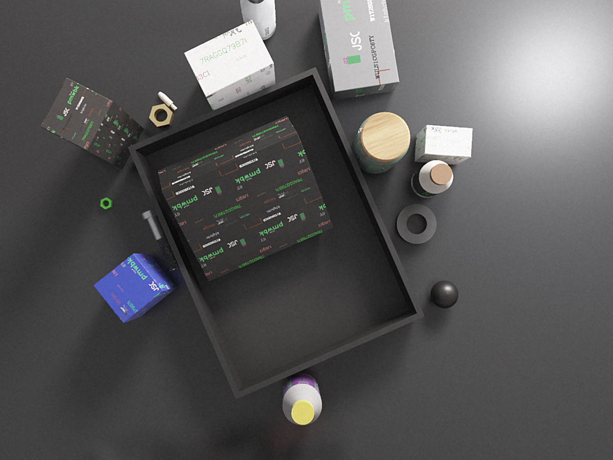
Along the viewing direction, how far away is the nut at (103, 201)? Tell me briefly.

Roughly 117.5 cm.

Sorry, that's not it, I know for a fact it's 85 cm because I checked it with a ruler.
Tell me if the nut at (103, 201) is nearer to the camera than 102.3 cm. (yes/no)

Yes.

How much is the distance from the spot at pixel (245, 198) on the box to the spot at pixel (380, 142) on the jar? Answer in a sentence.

It comes to 14.8 cm.

